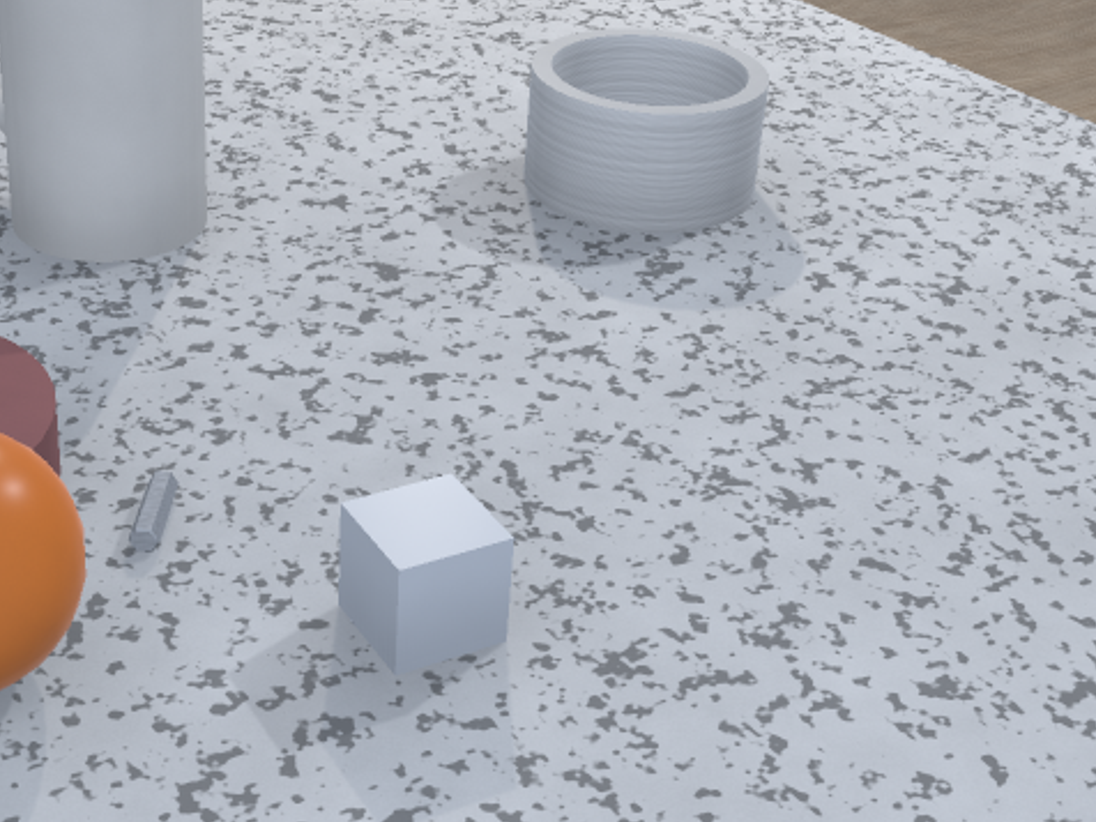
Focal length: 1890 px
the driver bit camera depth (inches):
20.7
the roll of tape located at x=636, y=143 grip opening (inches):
3.4
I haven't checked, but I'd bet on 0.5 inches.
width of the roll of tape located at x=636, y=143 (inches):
3.4
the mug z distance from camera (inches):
25.3
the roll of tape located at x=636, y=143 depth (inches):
27.4
